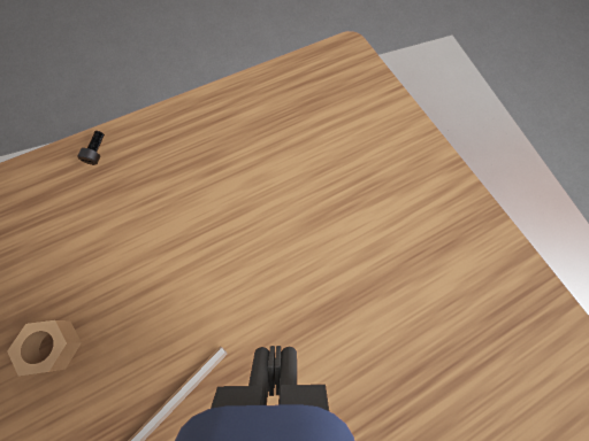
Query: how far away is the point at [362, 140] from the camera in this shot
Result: About 29.2 centimetres
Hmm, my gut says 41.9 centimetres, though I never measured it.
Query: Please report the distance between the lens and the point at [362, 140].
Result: About 29.2 centimetres
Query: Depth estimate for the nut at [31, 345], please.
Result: About 21.5 centimetres
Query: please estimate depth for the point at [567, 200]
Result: About 28.2 centimetres
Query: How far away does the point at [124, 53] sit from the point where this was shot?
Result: About 141.6 centimetres
